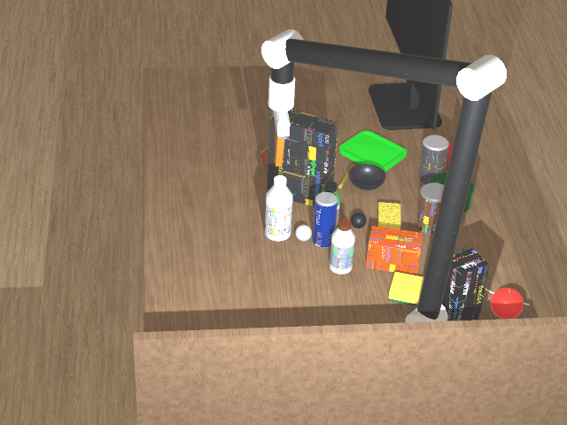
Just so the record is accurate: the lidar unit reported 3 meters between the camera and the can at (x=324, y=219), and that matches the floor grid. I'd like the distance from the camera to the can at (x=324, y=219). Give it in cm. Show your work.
Distance = 300.0 cm (your figure)
No estimate is needed, so the answer is 300.0 cm.
